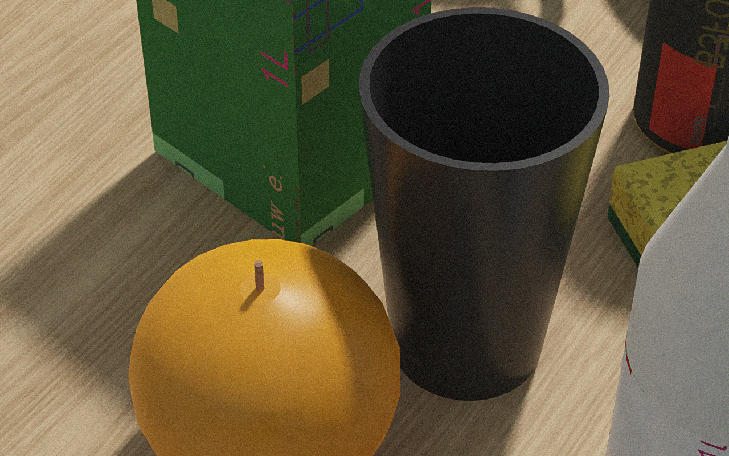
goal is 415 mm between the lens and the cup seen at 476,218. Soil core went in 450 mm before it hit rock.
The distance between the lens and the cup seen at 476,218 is 464 mm.
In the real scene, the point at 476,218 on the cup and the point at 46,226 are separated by 194 mm, point to point.
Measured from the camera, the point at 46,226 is 592 mm away.
